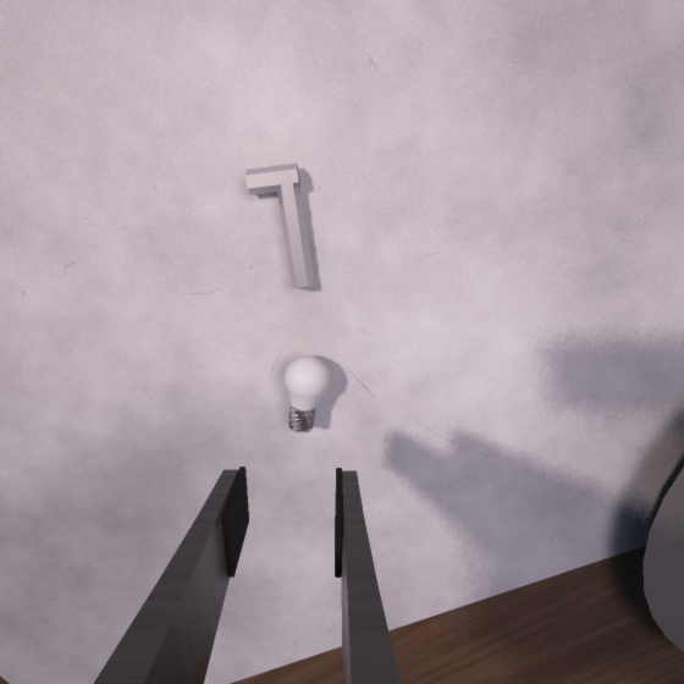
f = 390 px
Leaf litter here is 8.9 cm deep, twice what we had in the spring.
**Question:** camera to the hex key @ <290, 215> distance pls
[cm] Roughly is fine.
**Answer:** approximately 15 cm

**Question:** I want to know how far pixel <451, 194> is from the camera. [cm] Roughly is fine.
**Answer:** approximately 15 cm

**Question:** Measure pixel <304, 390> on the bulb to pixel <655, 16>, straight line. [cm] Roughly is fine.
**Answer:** approximately 18 cm

